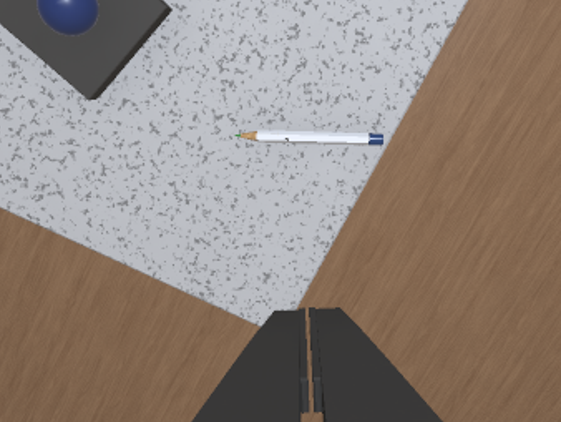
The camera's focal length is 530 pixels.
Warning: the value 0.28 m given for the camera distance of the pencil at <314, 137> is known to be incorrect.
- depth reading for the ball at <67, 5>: 0.356 m.
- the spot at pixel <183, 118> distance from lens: 0.433 m.
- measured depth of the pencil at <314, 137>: 0.424 m.
